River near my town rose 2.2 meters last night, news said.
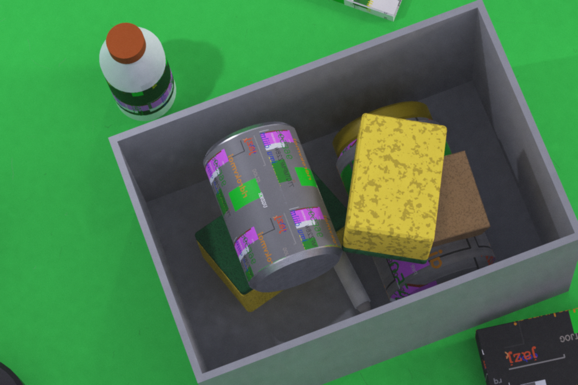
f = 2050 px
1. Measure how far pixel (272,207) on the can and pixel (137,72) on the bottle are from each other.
0.2 meters
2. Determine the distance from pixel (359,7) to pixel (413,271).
0.27 meters
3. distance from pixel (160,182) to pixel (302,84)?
0.17 meters
